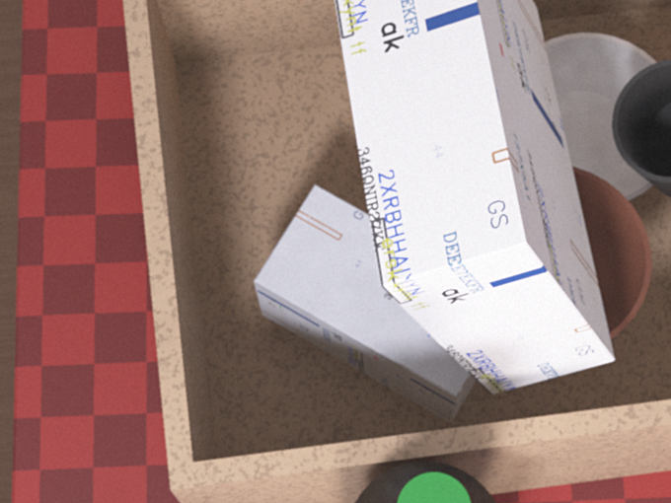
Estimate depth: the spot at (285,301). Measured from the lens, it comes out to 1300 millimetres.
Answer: 1300 millimetres
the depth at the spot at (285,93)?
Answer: 1453 millimetres
